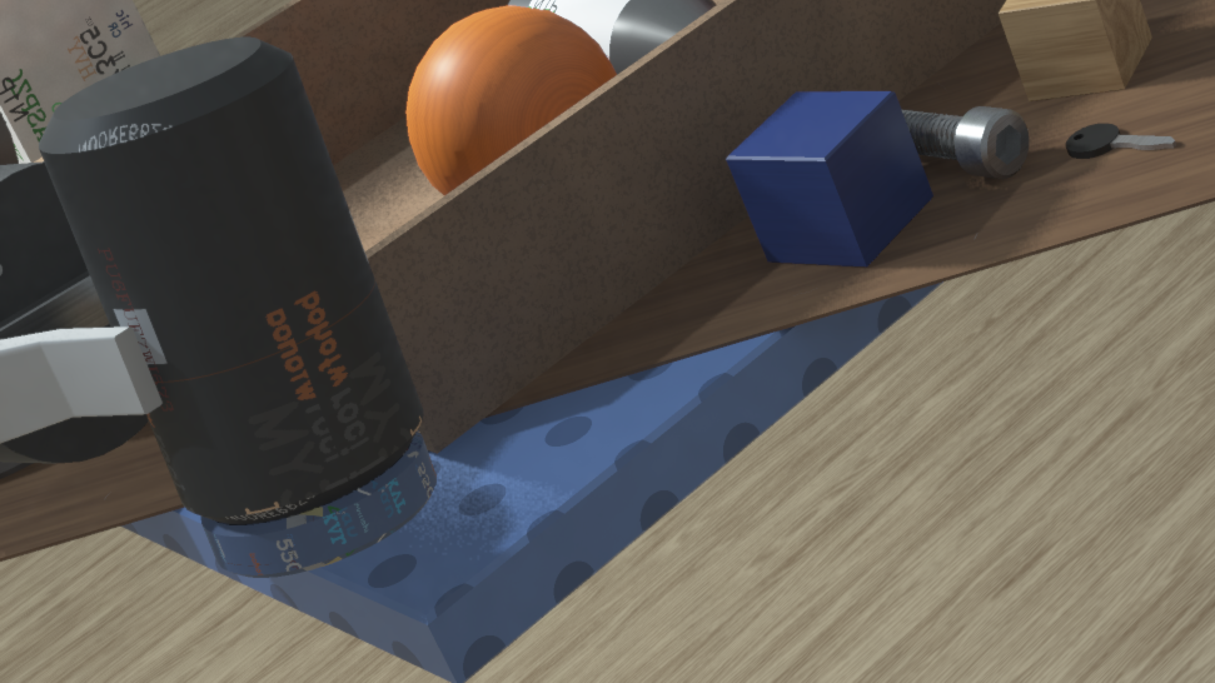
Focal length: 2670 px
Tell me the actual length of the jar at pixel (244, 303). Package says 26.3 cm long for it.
26.3 cm.

